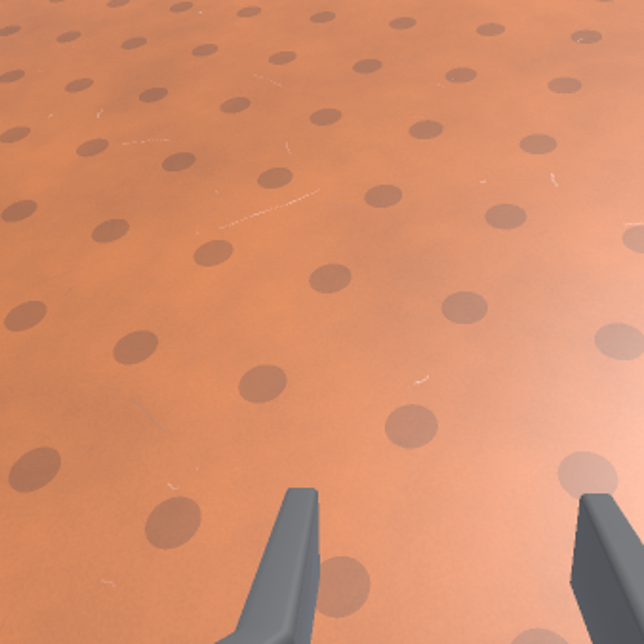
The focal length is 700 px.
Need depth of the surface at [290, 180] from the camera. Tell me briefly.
Somewhere near 24.1 centimeters.

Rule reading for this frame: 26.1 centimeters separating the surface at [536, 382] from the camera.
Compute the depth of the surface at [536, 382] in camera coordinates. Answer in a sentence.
It's 26.1 centimeters away.

